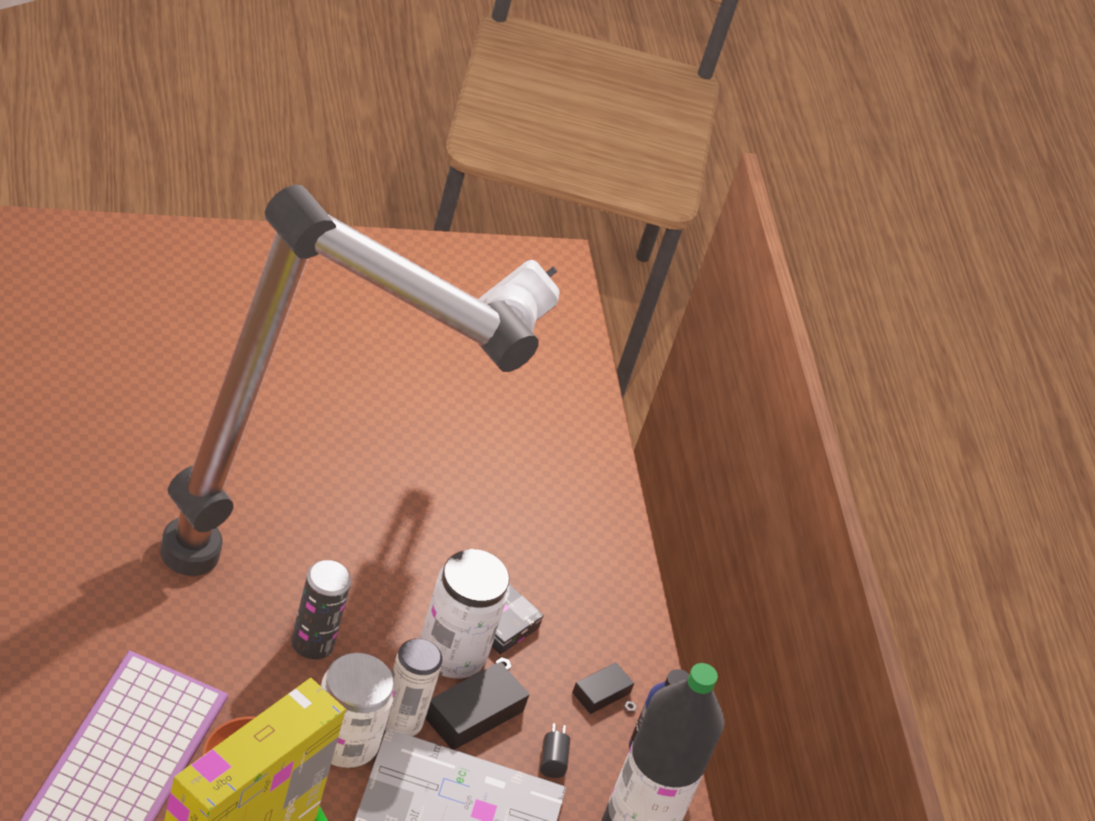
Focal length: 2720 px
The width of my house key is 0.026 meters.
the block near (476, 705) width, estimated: 0.07 meters
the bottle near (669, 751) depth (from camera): 3.04 meters
